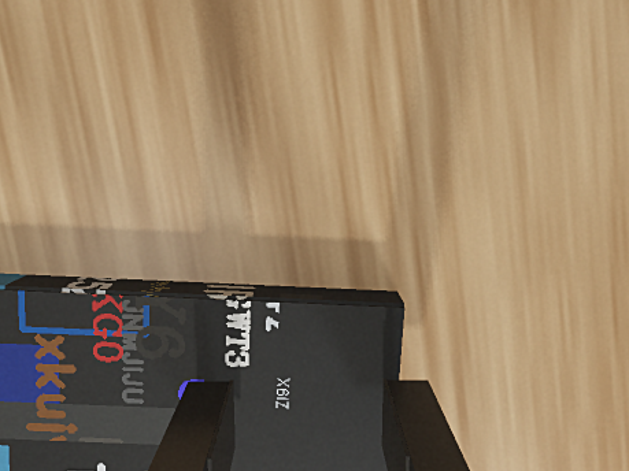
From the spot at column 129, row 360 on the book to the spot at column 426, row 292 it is 3.5 inches.
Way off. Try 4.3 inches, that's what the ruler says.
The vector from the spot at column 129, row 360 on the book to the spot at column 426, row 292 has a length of 4.3 inches.
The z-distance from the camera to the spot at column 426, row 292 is 8.5 inches.
